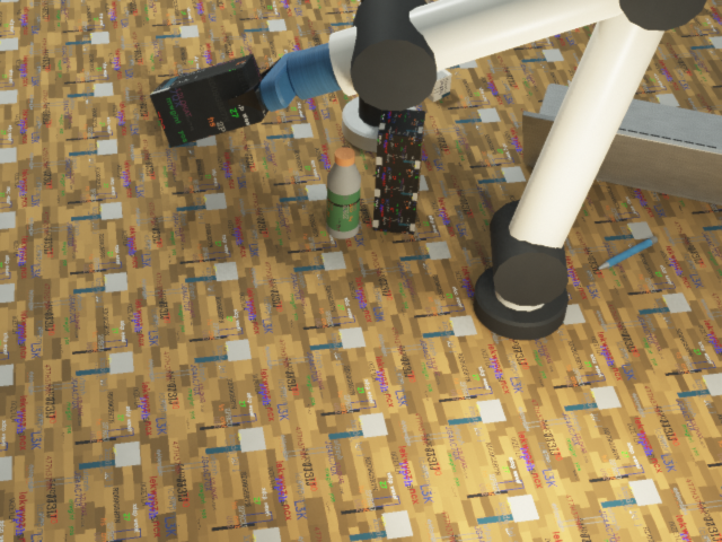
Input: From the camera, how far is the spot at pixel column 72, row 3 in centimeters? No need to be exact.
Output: 248
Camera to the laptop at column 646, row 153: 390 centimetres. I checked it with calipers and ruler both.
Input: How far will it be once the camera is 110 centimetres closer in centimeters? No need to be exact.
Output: 280
